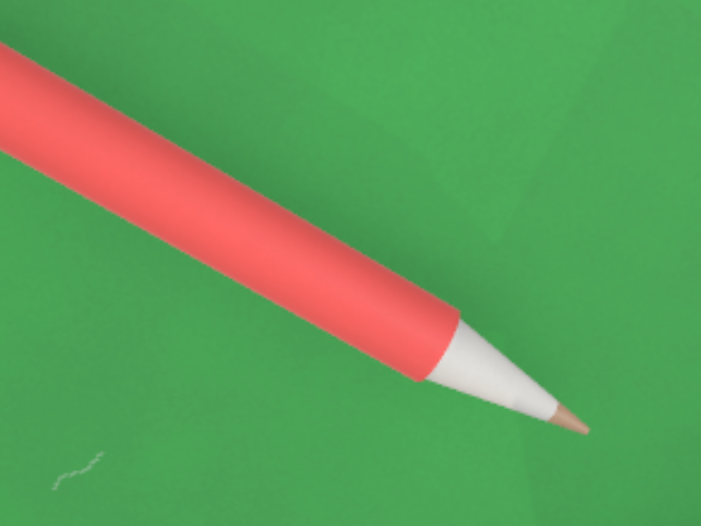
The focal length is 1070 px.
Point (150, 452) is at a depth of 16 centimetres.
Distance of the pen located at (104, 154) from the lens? 13.2 centimetres
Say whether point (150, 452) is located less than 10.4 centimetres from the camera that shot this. no
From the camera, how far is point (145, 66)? 13.8 centimetres
